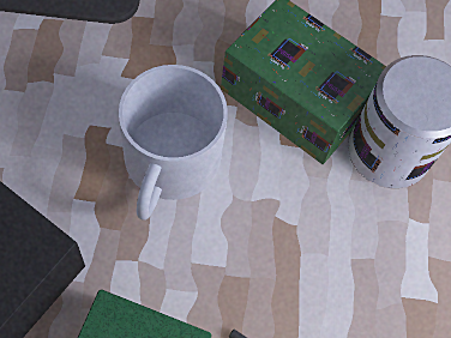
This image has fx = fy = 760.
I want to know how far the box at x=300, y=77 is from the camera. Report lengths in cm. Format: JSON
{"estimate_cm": 63.7}
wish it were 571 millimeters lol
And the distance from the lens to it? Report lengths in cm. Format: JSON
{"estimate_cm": 63.7}
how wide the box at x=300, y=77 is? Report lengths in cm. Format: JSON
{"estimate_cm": 12.3}
